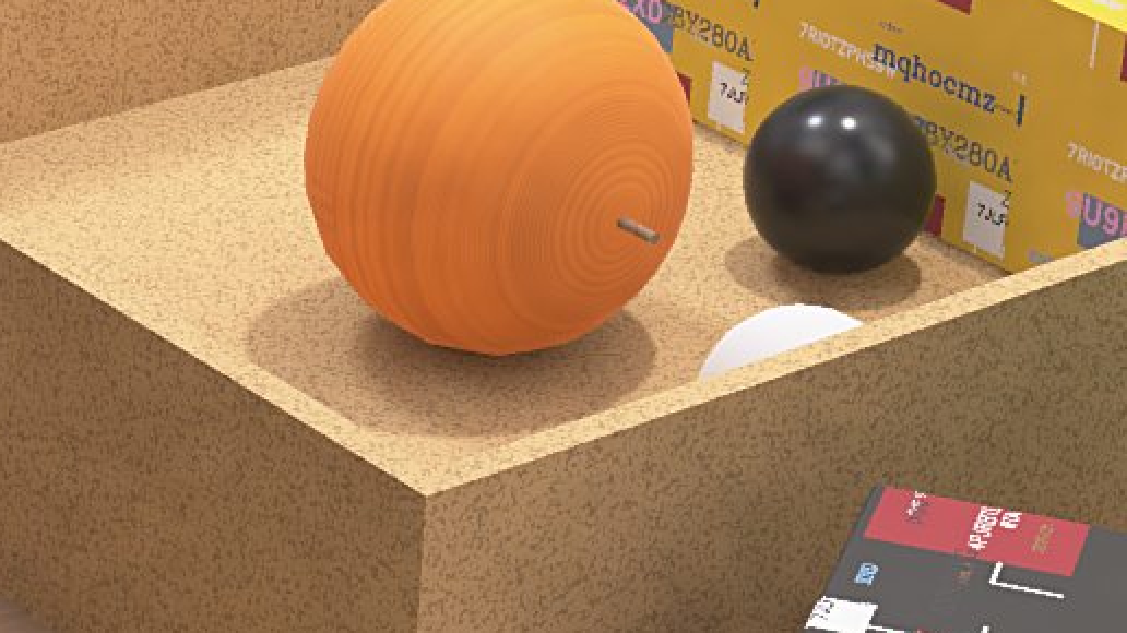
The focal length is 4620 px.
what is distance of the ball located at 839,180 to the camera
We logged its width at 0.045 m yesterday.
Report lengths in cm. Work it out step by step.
Real size ≈ 4.5 cm (given)
Opposite edges: (772, 247), (907, 111)
Apparent size = √((907 - 772)² + (247 - 111)²) = 192 px
Distance = focal length × real size / apparent size = 4620 × 4.5 / 192 = 108.3 cm
